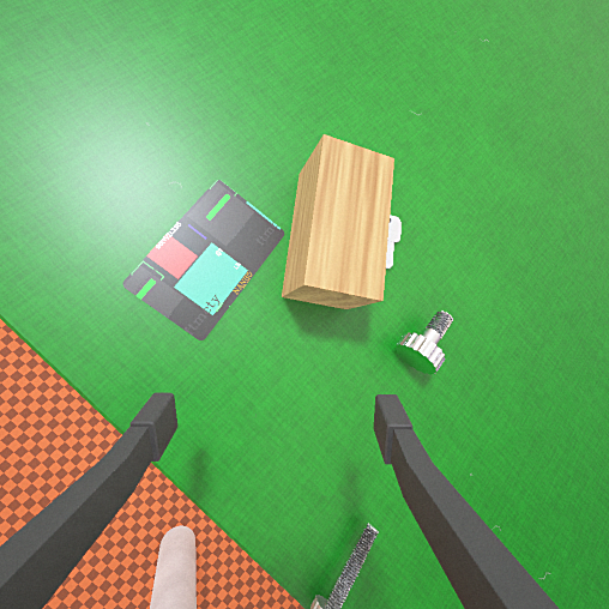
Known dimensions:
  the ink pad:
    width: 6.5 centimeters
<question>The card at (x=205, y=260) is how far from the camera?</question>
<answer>18.6 centimeters</answer>
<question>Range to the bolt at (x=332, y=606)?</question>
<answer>17.6 centimeters</answer>
